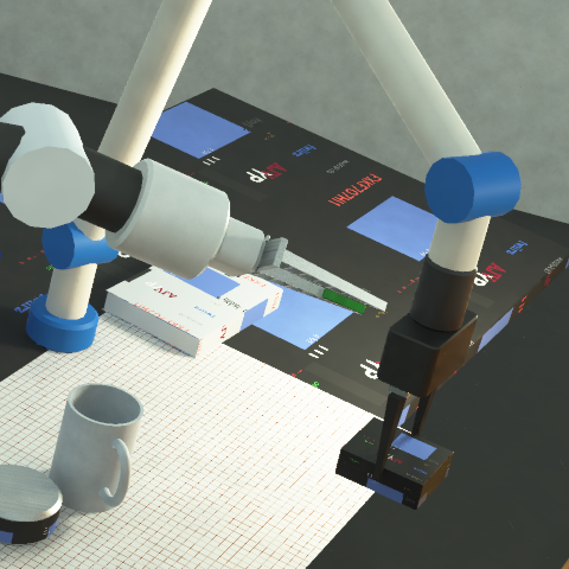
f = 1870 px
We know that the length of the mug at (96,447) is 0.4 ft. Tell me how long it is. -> 0.4 ft
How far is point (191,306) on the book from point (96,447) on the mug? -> Approx. 1.3 ft
